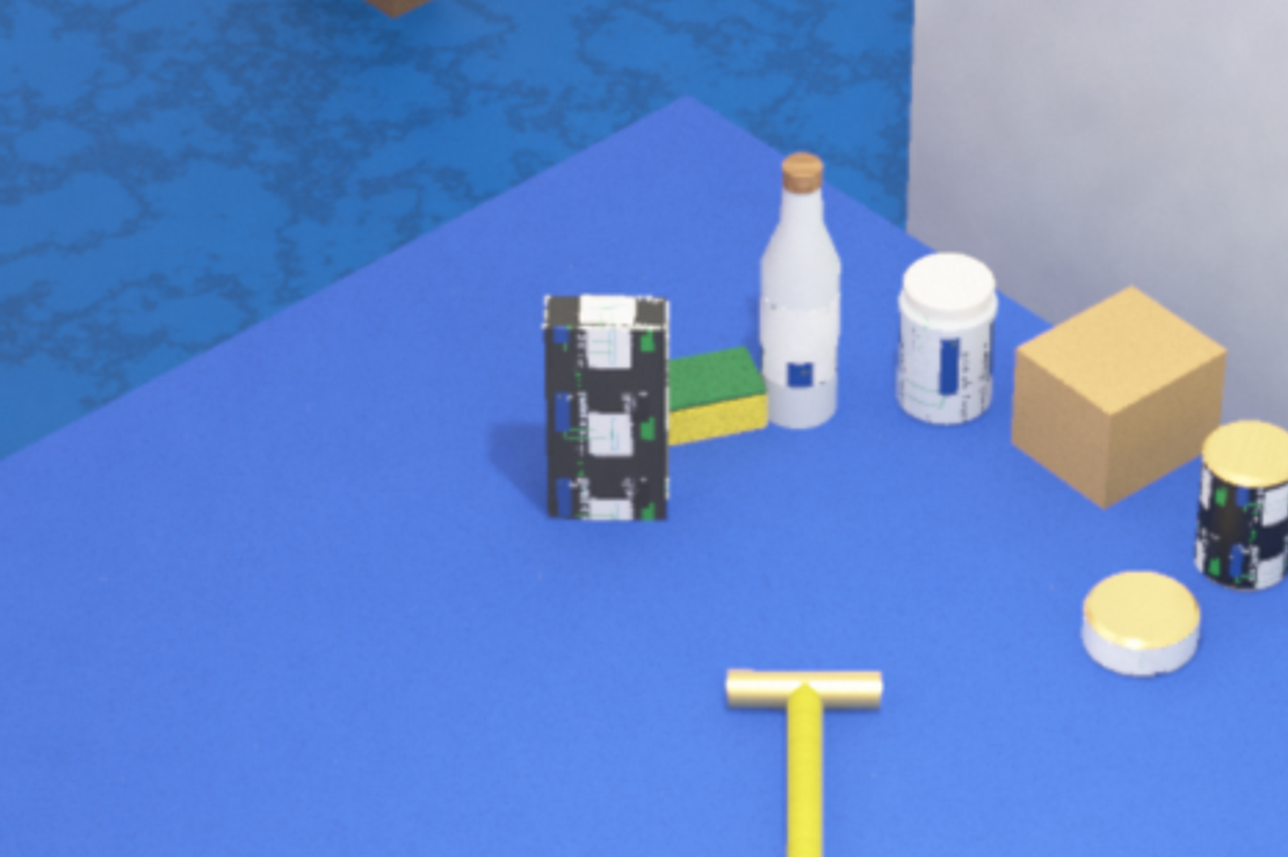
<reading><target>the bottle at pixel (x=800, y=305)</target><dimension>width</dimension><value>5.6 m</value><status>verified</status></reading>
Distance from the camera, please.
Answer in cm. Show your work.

5.6 m can't be right, so I'll go by the picture.
Physical size ~ 5.9 cm
Endpoints: (761, 291), (838, 291)
Size in pixels = 838 - 761 = 77 px
Focal length ~ 4890 px
Depth = focal length * physical size / size in pixels = 4890 * 5.9 / 77 = 374.7 cm
